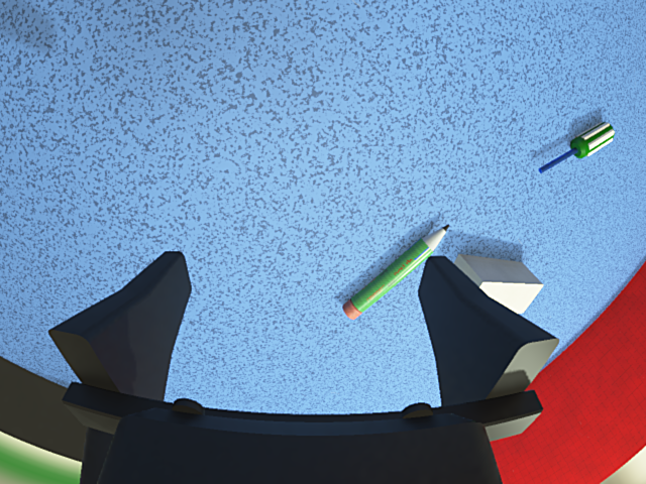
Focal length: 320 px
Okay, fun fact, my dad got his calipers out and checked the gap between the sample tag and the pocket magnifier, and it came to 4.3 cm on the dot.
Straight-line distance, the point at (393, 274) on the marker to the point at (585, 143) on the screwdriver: 22 cm.
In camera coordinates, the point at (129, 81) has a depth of 13 cm.
